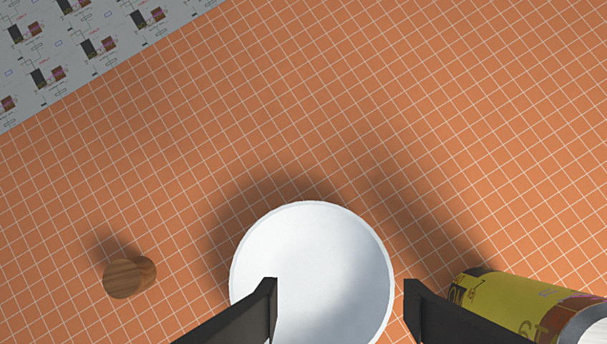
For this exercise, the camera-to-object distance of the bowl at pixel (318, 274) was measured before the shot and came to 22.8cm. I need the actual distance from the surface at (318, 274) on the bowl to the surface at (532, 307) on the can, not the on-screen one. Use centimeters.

Around 12 cm.

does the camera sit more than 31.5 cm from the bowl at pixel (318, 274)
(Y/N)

N.

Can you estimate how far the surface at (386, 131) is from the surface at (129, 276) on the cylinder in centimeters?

Around 19.1 cm.

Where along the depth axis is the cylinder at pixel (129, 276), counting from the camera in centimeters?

Around 21.6 cm.

